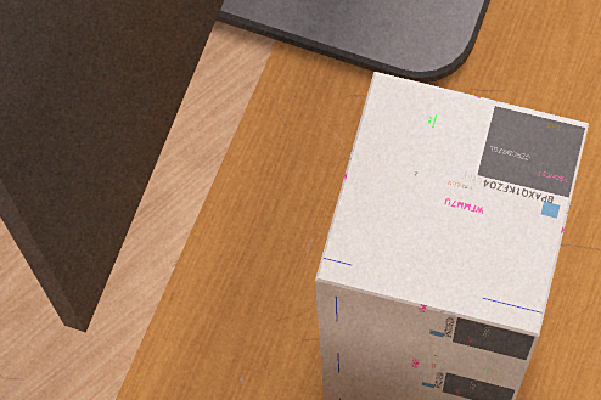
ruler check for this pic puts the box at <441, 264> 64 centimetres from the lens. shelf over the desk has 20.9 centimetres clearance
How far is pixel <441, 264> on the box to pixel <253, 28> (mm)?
324 mm
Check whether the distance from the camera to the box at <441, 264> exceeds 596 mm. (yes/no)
Yes
